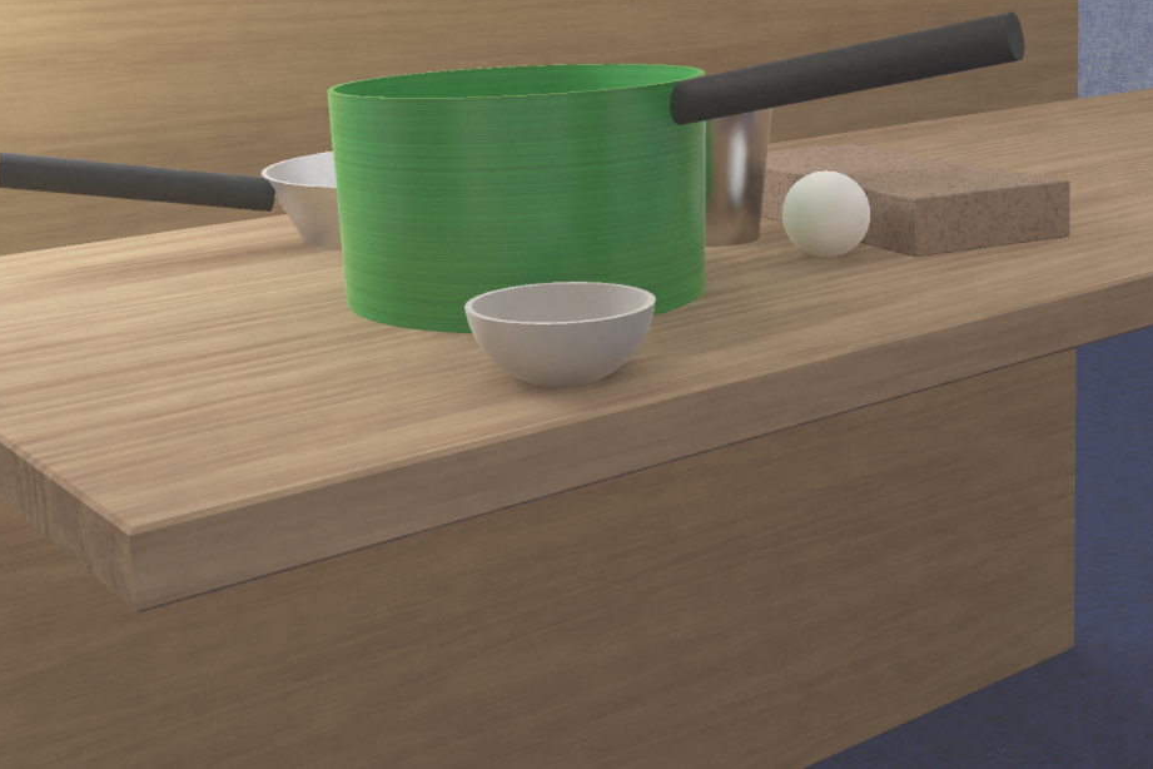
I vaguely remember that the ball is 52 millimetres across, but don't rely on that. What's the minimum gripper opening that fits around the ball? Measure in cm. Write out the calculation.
Depth: about 89.9 cm
Edges: (783, 214), (869, 214)
Span in the image = 869 - 783 = 86 px
Focal length: about 1600 px
Real span = depth * span in the image / focal length = 89.9 * 86 / 1600 = 4.8 cm
